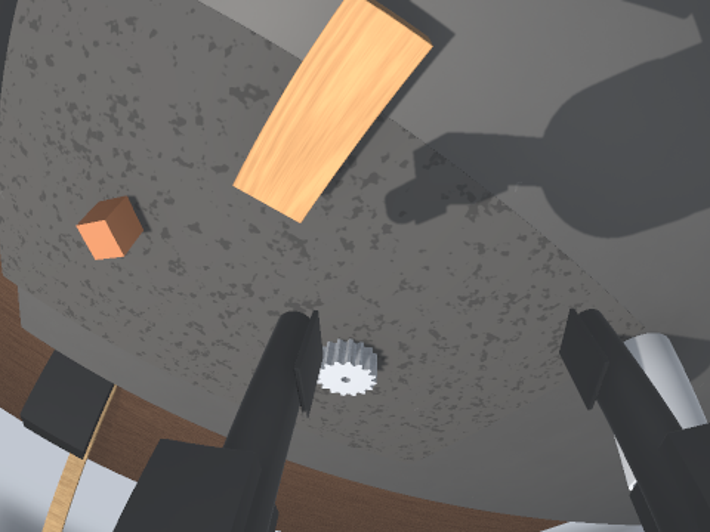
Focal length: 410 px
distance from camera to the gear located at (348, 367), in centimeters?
25 cm.
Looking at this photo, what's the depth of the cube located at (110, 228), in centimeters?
18.6 cm.
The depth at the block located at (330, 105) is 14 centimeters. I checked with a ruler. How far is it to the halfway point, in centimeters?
7 cm.
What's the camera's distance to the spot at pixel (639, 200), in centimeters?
17.6 cm.
